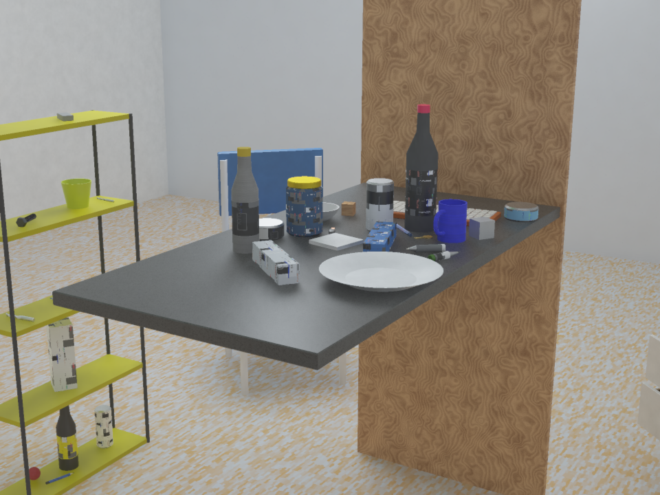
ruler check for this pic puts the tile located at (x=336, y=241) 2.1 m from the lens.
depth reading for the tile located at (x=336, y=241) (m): 2.1
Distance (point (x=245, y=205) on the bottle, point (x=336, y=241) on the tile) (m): 0.23
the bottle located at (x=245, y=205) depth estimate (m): 2
